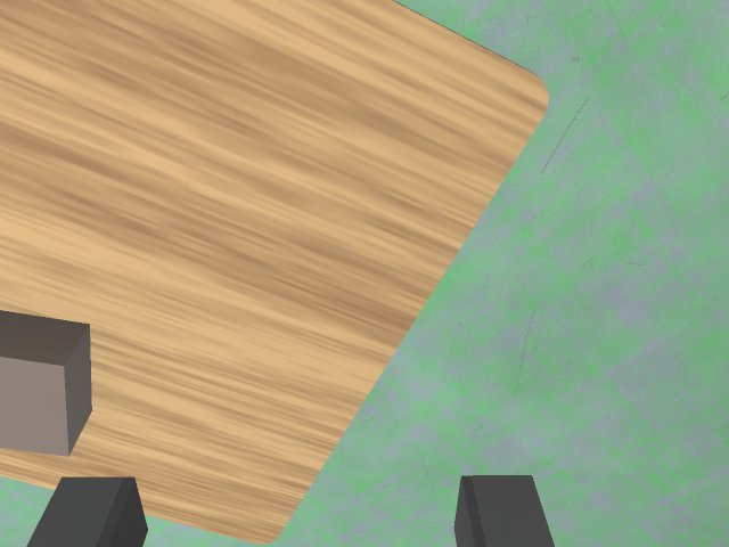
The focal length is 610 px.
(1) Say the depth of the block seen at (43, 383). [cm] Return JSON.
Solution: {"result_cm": 18.9}
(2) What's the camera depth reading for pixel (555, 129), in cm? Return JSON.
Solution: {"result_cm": 17.3}
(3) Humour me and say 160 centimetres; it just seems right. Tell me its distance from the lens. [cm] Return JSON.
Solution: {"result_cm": 17.3}
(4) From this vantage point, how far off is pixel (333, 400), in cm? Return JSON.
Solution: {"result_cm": 22.4}
